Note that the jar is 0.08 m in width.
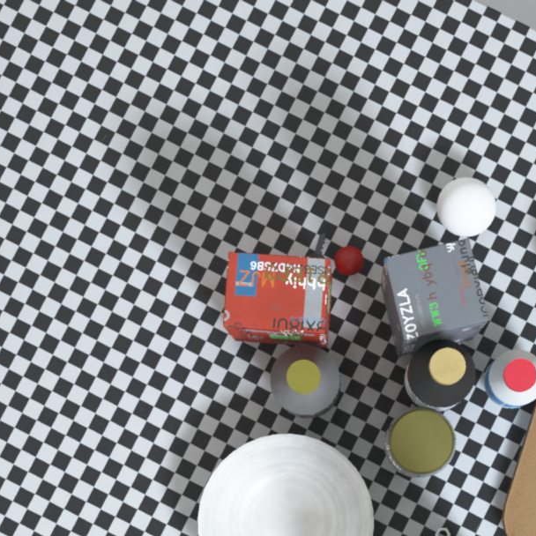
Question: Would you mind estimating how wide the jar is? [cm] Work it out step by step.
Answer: Actual size ≈ 8.0 cm (your figure)
No estimate is needed, so the answer is 8.0 cm.
